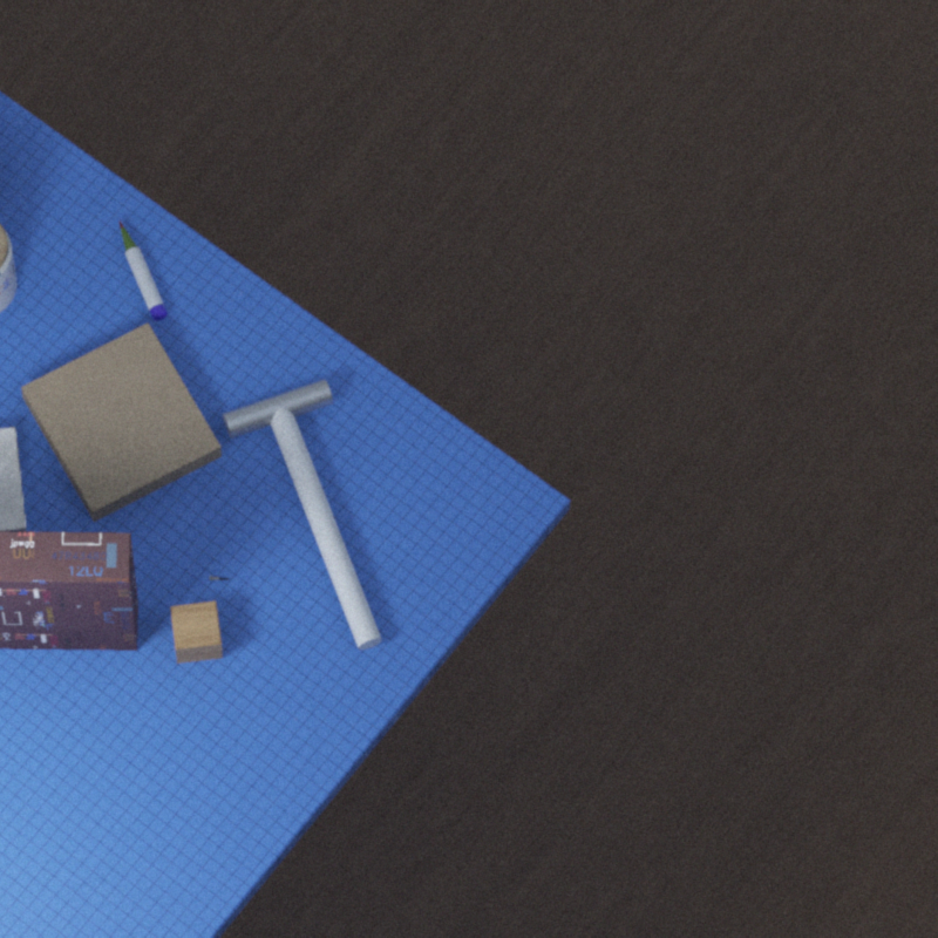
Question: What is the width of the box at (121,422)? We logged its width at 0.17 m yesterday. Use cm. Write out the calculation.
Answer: Physical span ≈ 17.0 cm (given)
So the width is 17.0 cm.
